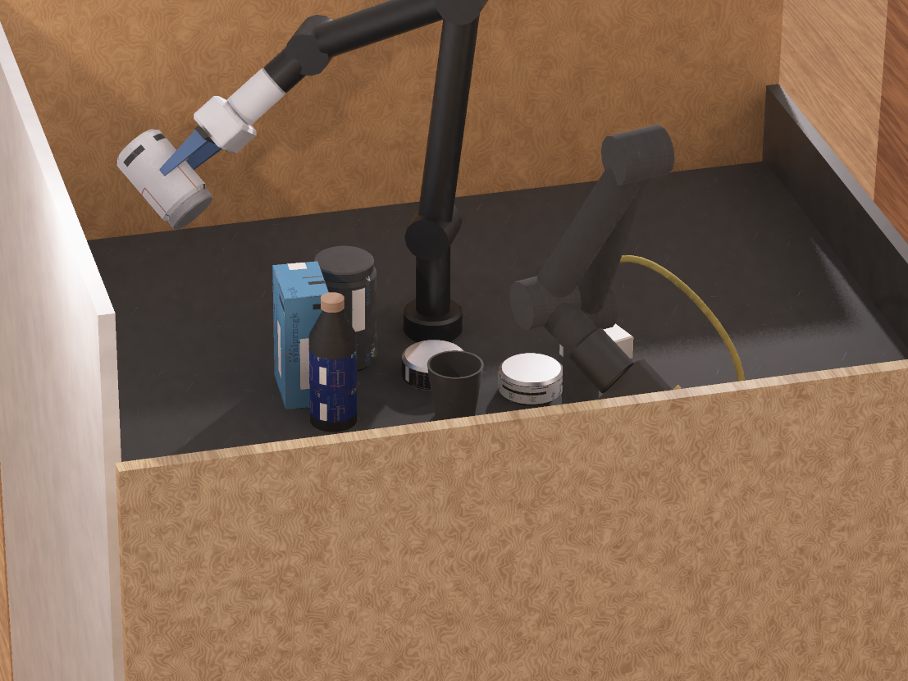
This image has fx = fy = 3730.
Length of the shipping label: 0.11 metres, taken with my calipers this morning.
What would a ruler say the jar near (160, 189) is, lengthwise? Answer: The longest visible dimension of the jar near (160, 189) is 0.13 metres.
